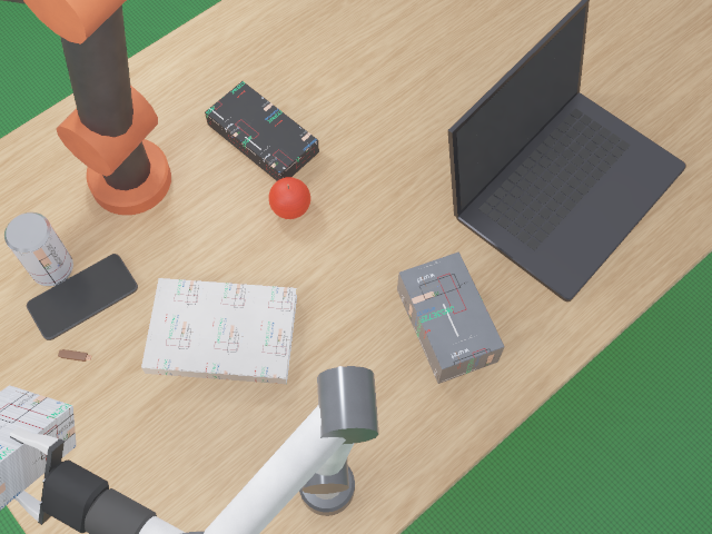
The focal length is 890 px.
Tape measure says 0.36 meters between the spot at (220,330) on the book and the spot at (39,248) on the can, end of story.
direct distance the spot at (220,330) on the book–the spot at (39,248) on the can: 0.36 meters
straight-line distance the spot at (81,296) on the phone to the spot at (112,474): 0.36 meters
